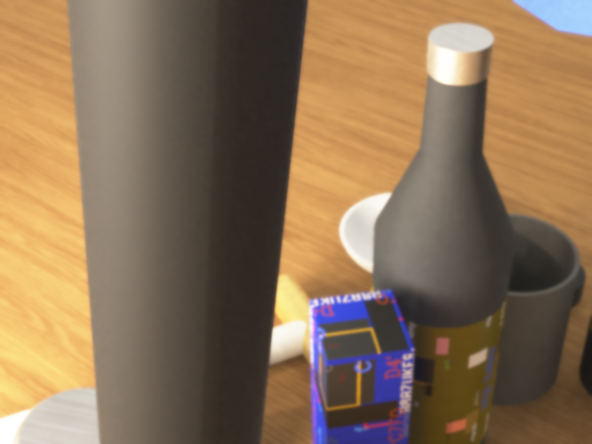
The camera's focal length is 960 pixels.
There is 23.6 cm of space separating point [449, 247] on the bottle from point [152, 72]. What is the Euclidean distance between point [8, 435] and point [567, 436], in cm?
29.9
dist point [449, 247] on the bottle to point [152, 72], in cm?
23.6
